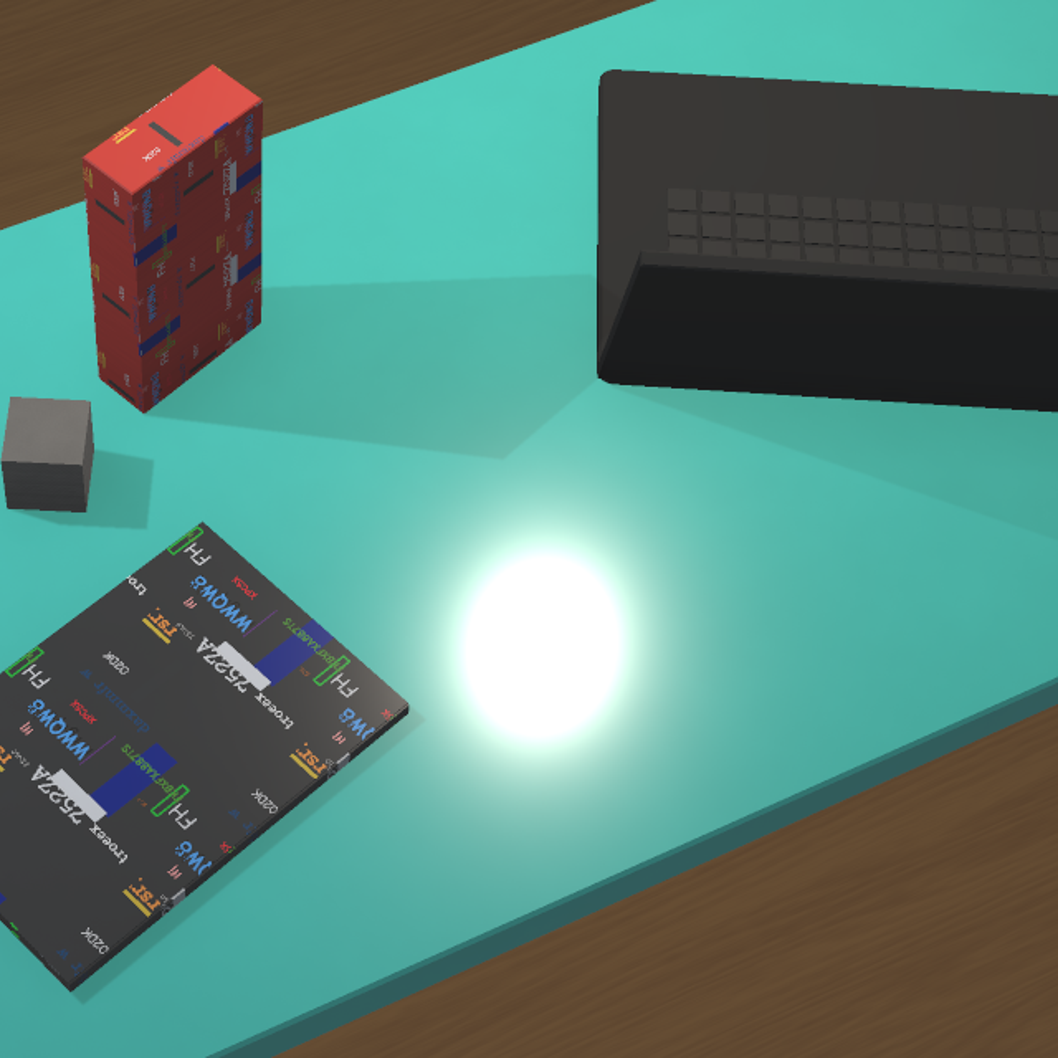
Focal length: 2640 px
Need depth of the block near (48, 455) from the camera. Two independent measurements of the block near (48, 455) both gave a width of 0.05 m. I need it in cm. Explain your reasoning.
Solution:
Physical span = 5.0 cm (your figure)
Edges: (2, 452), (92, 457)
Span in pixels = sqrt((92 - 2)^2 + (457 - 452)^2) = 90 px
Distance from the camera = focal length * physical span / span in pixels = 2640 * 5.0 / 90 = 146.7 cm
